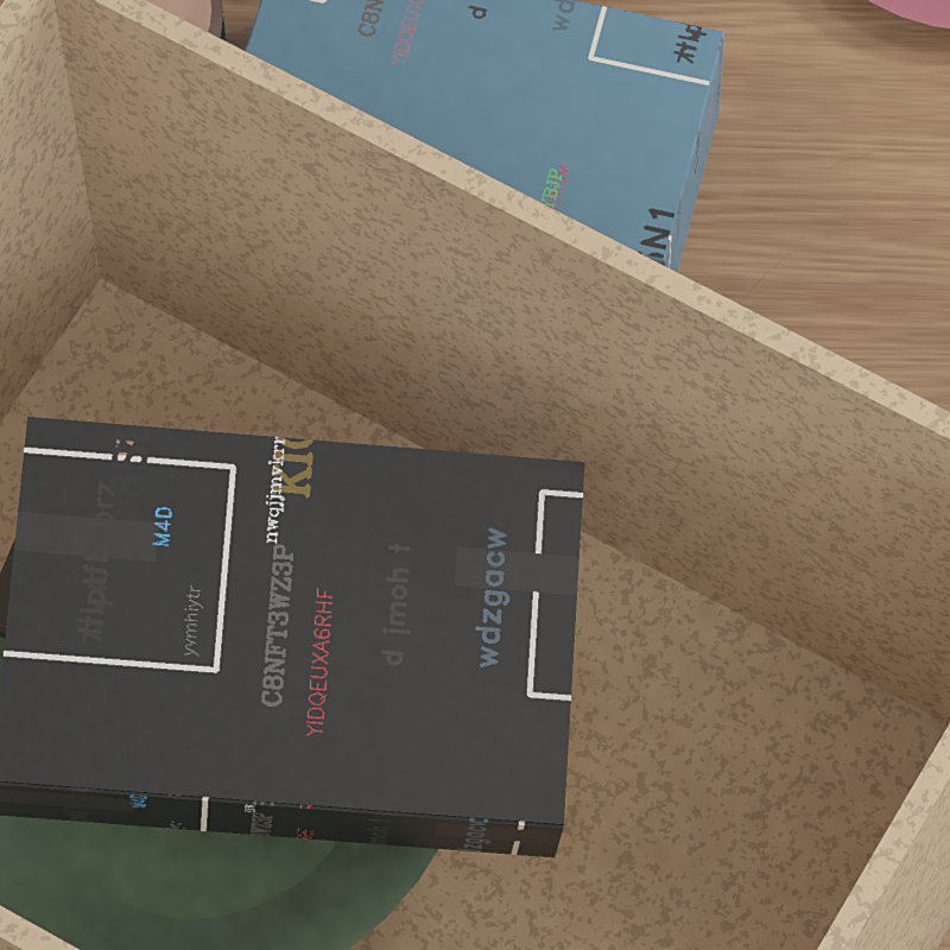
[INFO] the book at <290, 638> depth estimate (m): 1.64
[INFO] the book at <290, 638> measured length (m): 0.18
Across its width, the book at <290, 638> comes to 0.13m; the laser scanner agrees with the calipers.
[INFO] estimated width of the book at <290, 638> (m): 0.13
